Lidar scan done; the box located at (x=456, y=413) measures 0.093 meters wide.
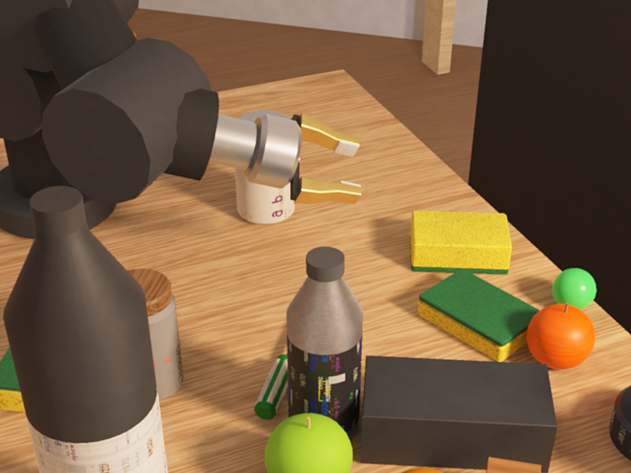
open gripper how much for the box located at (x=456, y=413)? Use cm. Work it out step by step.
True size = 9.3 cm (from the question)
There's nothing to calculate: the width is 9.3 cm.
